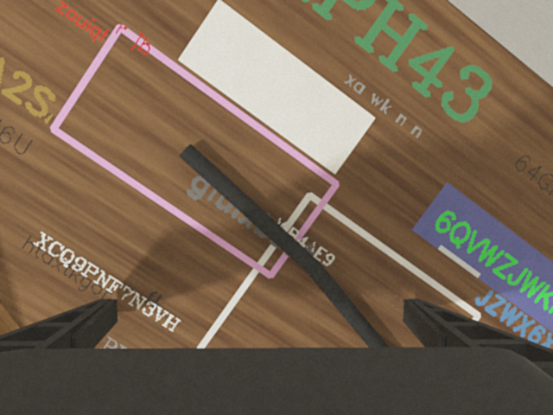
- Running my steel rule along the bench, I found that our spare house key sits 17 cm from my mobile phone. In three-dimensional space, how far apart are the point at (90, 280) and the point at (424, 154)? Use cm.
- 13.9 cm.
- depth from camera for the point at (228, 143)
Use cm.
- 14.2 cm.
